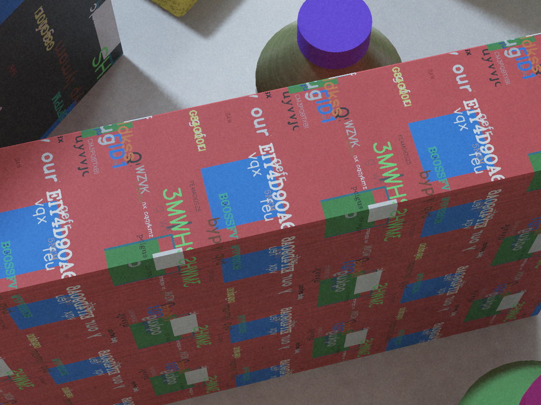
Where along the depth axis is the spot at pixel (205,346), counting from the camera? 47 cm
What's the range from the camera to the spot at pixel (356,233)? 39.5 cm
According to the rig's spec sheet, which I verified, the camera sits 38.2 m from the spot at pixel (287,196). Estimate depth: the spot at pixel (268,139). 39.1 cm
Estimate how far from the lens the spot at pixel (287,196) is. It looks closer to 38.2 cm, so I'd double-check that 38.2 m.
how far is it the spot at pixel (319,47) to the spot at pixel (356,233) 9 cm
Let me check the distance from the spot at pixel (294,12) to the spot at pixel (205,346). 23.1 cm
